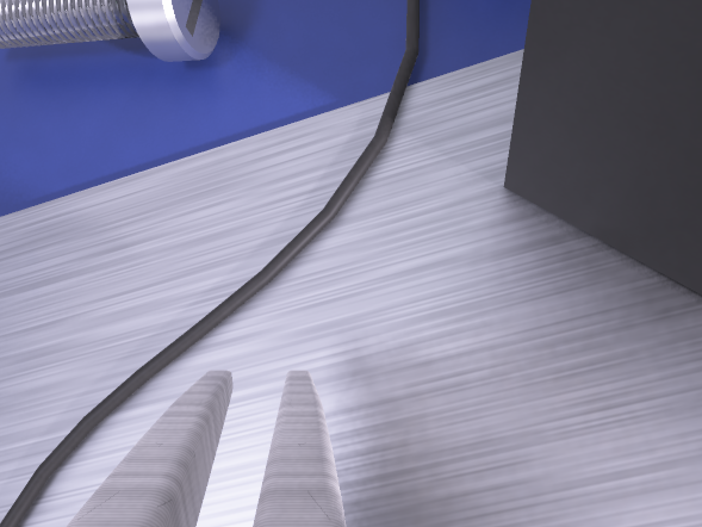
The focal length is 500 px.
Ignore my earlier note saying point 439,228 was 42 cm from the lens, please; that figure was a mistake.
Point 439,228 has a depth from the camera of 11.8 cm.
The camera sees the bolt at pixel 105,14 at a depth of 14.3 cm.
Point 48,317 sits 13.3 cm from the camera.
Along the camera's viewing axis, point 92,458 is 11.8 cm out.
